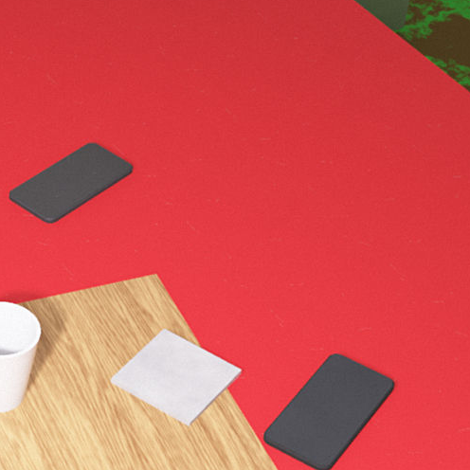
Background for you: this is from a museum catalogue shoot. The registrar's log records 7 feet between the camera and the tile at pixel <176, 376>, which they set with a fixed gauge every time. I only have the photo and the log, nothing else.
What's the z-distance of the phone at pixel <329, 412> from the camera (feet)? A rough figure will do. 7
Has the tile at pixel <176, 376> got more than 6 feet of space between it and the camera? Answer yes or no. yes
